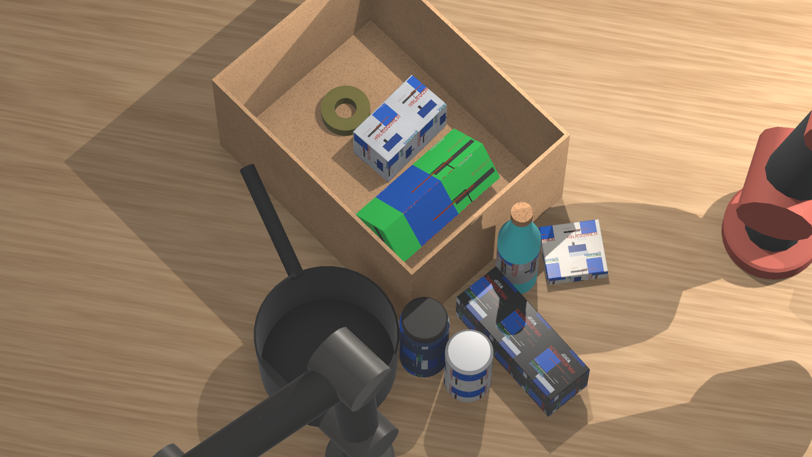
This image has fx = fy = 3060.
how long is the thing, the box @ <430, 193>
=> 0.2 m
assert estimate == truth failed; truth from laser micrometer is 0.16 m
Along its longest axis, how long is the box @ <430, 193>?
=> 0.16 m
